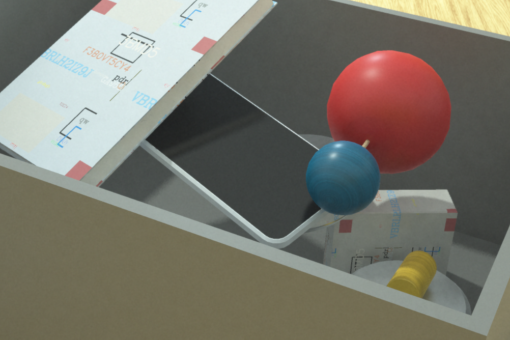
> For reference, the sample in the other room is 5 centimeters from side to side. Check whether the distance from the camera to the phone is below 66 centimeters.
Yep
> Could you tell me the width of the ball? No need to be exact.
4 centimeters
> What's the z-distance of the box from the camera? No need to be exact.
58 centimeters
